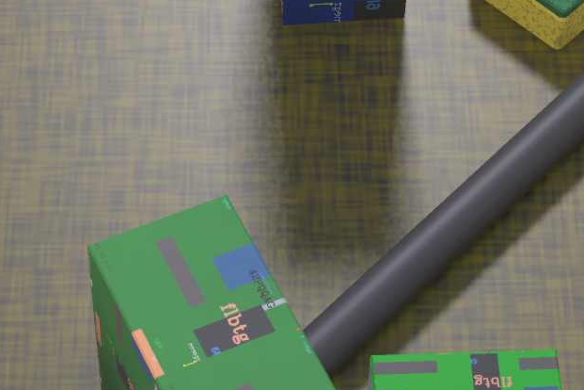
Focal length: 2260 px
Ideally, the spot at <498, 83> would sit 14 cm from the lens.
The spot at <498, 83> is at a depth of 118 cm.
